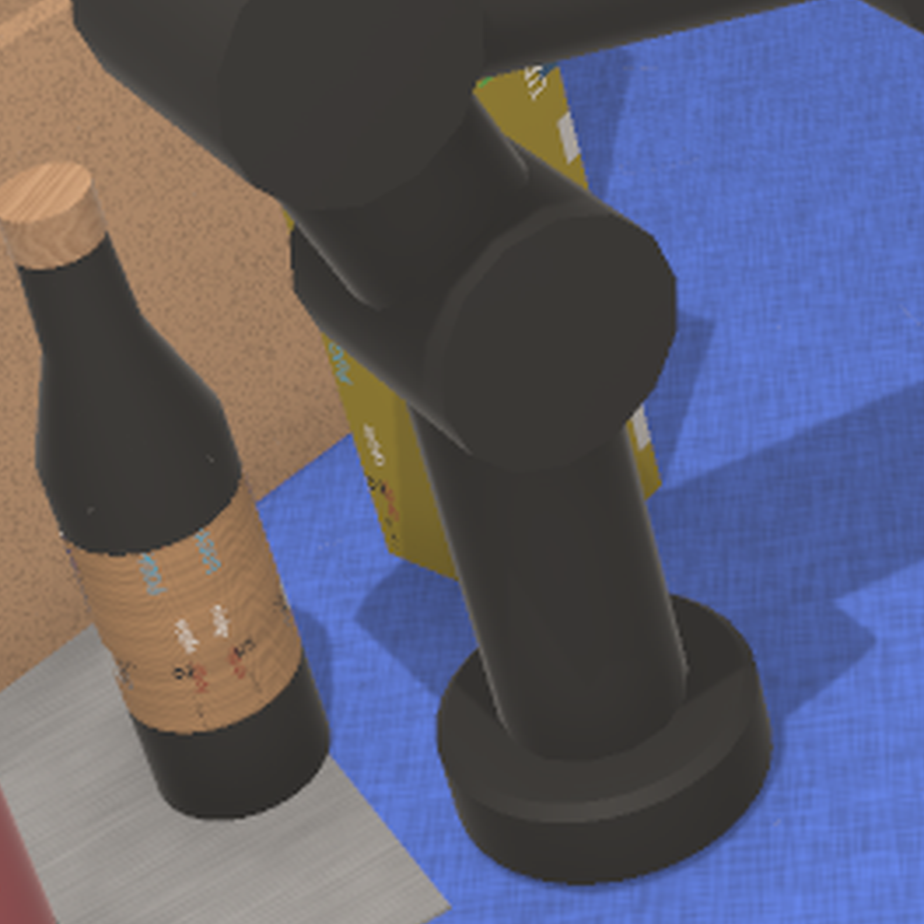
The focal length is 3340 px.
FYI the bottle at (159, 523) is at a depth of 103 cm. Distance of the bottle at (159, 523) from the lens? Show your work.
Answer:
Depth ≈ 103.0 cm (your figure)
Answer: 103.0 cm
